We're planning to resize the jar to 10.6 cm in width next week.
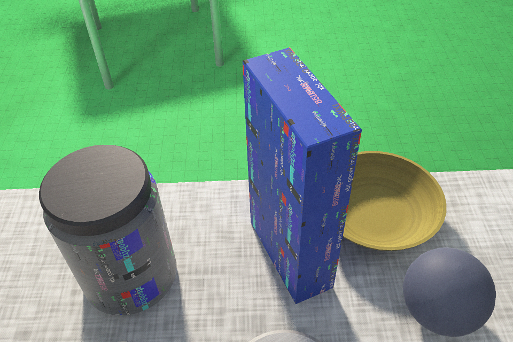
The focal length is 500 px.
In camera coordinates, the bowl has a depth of 48.5 cm.
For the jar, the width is 7.8 cm.
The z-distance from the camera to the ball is 35.7 cm.
